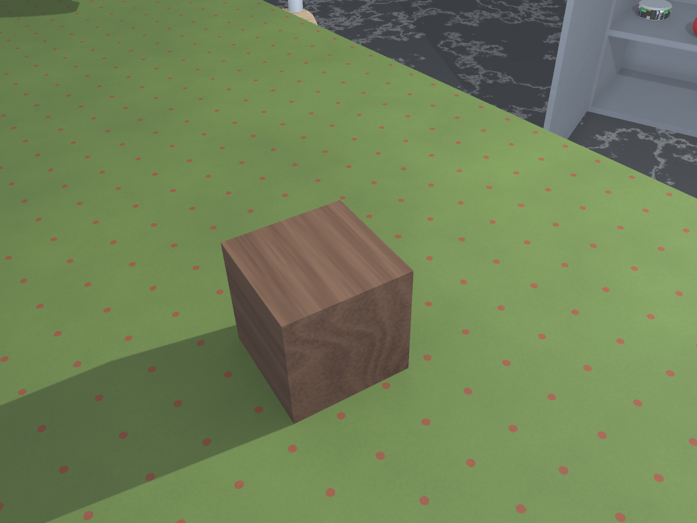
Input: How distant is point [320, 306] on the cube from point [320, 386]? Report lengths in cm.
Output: ~2.8 centimetres
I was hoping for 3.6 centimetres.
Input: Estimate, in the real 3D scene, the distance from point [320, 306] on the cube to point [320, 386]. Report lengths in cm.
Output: ~2.8 centimetres
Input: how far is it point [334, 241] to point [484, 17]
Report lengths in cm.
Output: ~252.8 centimetres
